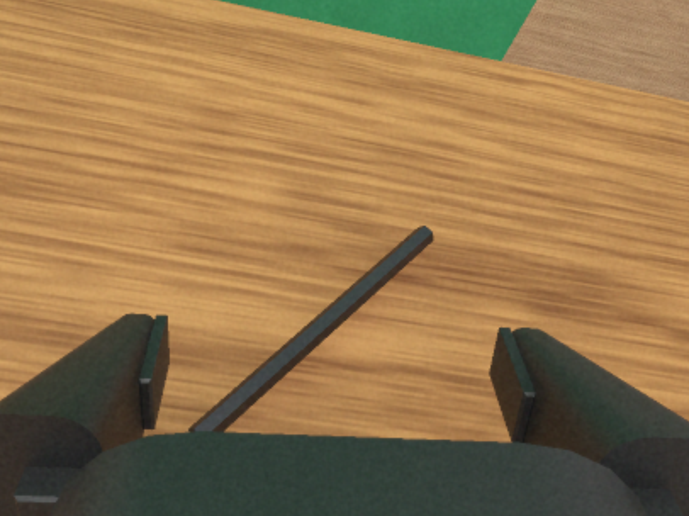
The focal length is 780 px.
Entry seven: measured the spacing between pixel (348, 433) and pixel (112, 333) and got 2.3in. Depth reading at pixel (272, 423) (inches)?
6
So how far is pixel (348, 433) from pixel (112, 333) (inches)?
2.3
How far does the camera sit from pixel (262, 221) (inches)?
7
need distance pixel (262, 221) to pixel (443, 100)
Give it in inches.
2.8
